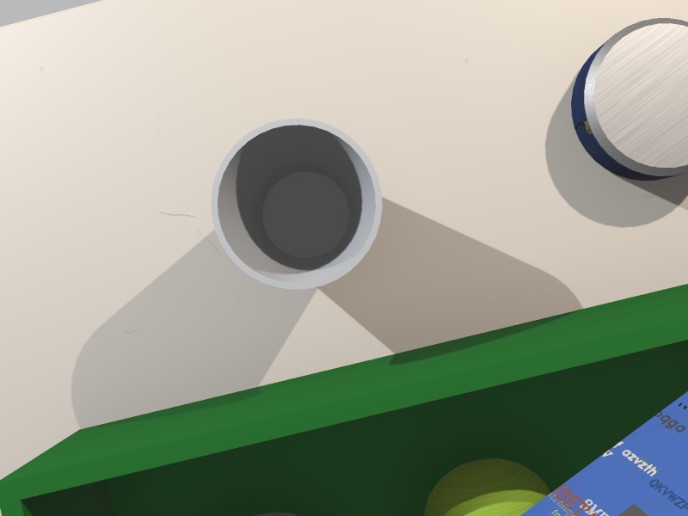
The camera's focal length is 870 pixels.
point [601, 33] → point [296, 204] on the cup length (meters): 0.2
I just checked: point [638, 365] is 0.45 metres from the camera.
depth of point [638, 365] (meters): 0.45
